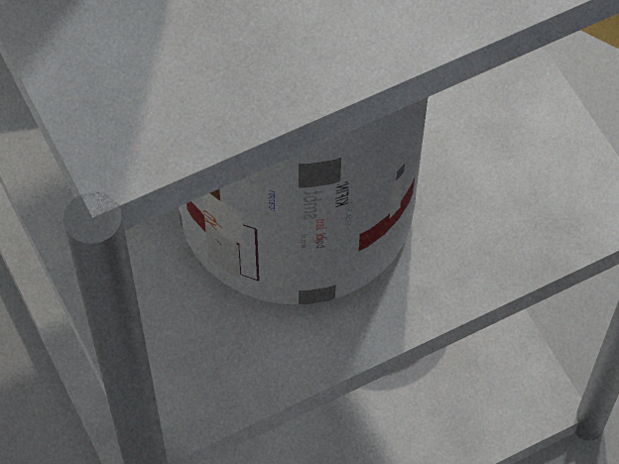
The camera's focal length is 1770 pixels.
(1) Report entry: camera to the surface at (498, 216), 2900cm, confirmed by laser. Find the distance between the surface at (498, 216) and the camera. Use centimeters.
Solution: I think there's been a mix-up: it looks like 64.1cm, not 2900cm.
